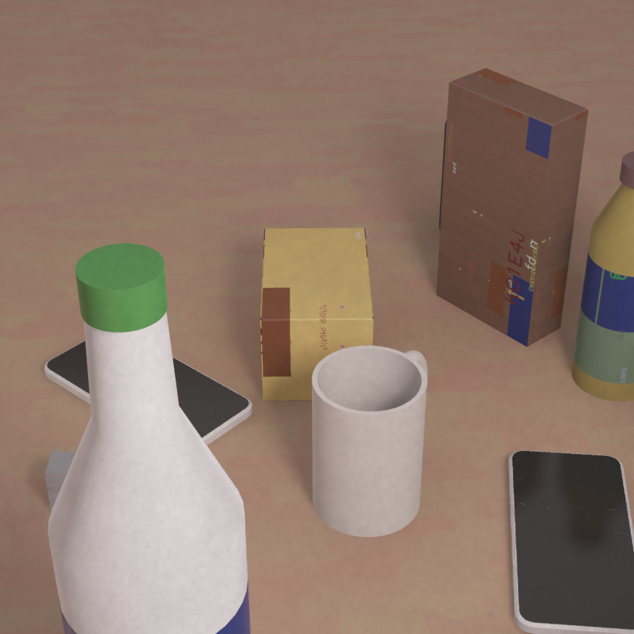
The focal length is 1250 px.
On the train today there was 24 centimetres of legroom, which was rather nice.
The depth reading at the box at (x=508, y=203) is 86 centimetres.
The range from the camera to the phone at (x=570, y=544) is 72 centimetres.
